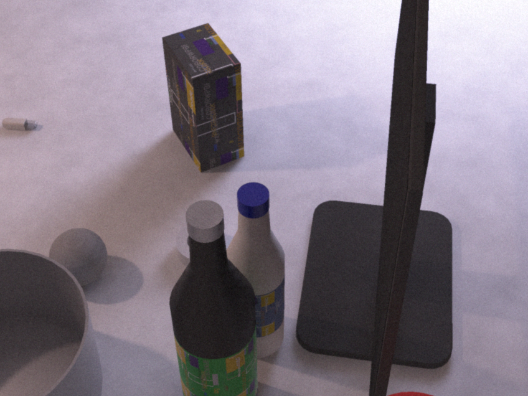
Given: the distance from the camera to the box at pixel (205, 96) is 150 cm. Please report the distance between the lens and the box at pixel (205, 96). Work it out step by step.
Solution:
Distance from the camera = 150.0 cm (as stated)
No estimate is needed, so the answer is 150.0 cm.
